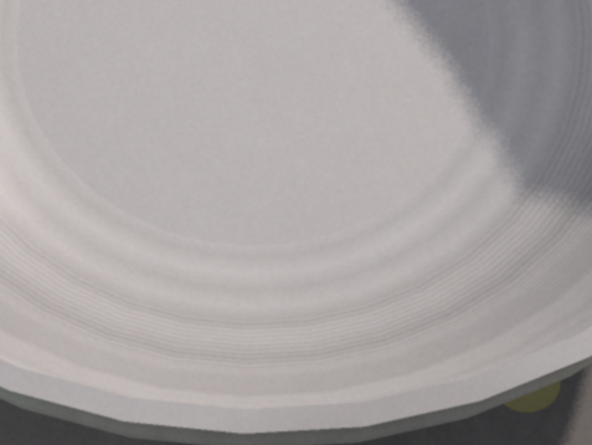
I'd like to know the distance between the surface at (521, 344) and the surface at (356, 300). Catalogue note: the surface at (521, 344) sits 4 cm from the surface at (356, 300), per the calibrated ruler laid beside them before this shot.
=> I get 4 cm.
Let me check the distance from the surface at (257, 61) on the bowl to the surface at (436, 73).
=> It comes to 3.1 cm.
